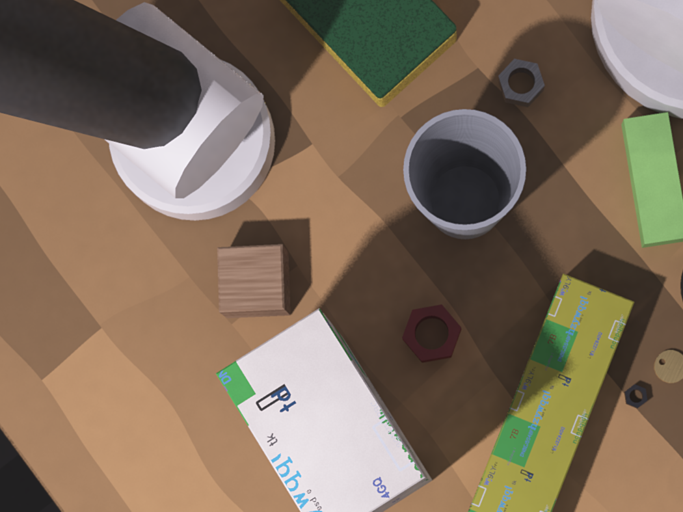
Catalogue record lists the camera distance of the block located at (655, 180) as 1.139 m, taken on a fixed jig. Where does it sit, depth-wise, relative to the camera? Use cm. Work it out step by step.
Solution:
Distance = 113.9 cm (as stated)
There's nothing to calculate: the depth is 113.9 cm.
